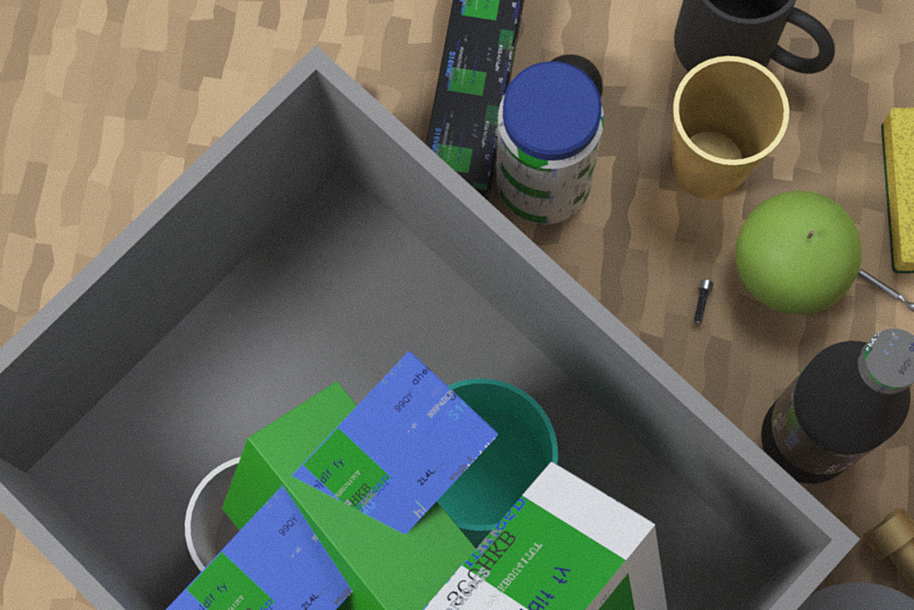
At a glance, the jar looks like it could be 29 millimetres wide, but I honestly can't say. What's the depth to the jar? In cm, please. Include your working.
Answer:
Physical size ≈ 5.9 cm
Edges: (498, 141), (599, 144)
Size in pixels = √((599 - 498)² + (144 - 141)²) = 101 px
Focal length ≈ 1720 px
Depth = focal length · physical size / size in pixels = 1720 · 5.9 / 101 = 100.5 cm
